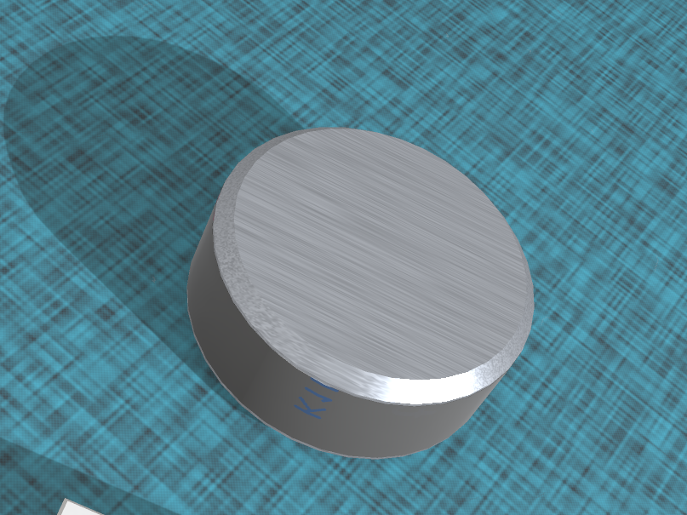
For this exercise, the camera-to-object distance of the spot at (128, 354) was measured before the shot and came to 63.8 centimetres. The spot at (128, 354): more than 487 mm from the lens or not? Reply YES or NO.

YES

